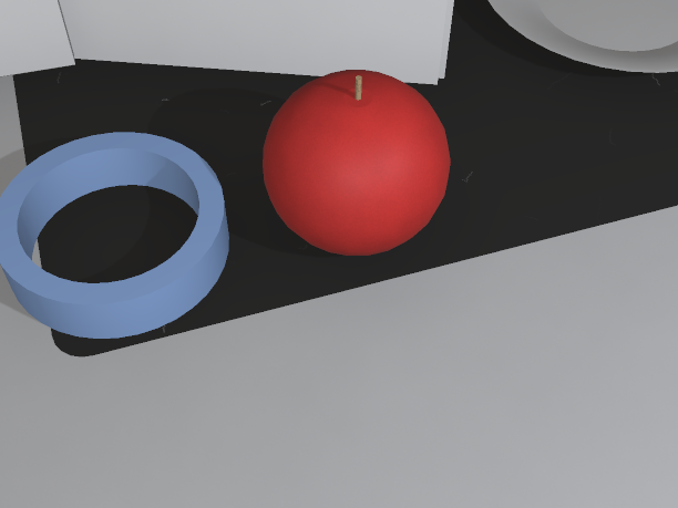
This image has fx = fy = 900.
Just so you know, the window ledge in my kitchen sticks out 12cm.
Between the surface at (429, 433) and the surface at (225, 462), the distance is 7.8cm.
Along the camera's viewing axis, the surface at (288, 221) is 37.2cm out.
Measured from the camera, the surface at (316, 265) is 39.5cm away.
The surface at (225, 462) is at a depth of 33.7cm.
